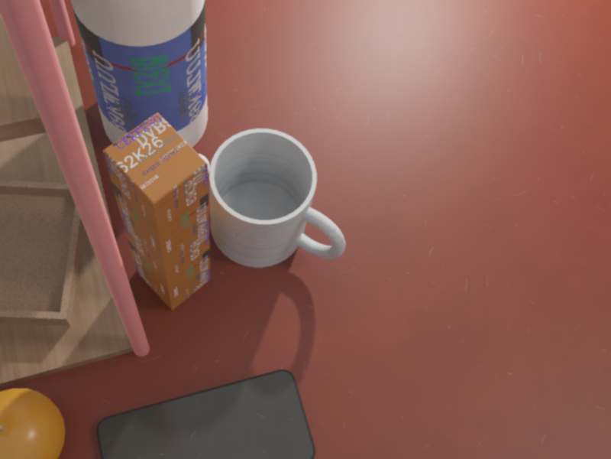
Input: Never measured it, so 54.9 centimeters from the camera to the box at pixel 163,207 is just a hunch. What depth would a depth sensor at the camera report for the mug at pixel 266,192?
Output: The range from the camera to the mug at pixel 266,192 is 62.5 centimeters.
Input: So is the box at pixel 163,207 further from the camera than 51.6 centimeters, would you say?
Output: no
